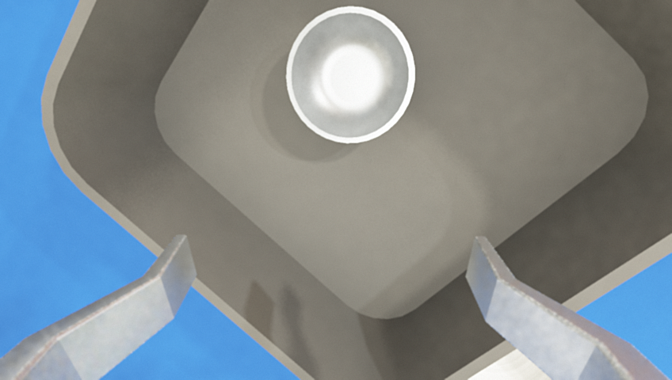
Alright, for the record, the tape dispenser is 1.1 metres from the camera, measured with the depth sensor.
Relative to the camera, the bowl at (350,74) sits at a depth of 0.235 metres.
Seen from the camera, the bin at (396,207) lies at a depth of 0.261 metres.
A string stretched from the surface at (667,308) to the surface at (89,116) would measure 0.409 metres.
